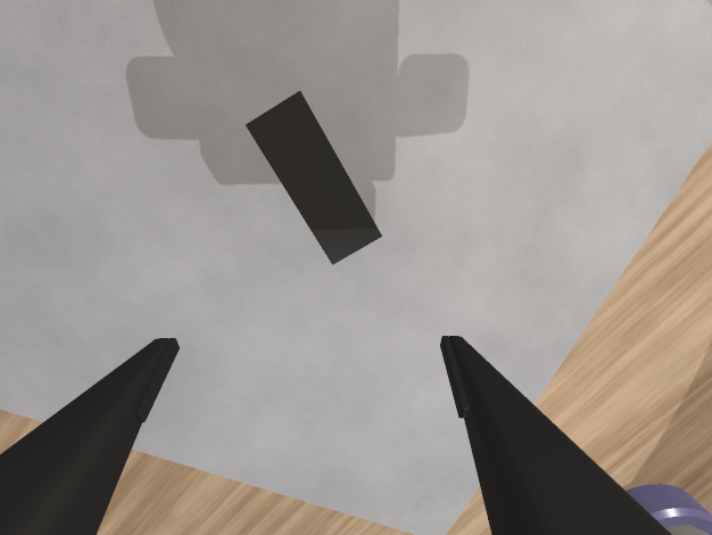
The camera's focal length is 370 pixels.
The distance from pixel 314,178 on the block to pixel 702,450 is 306 mm.
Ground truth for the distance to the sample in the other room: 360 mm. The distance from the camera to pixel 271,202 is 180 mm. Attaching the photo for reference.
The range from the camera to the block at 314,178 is 149 mm.
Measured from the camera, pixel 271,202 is 180 mm away.
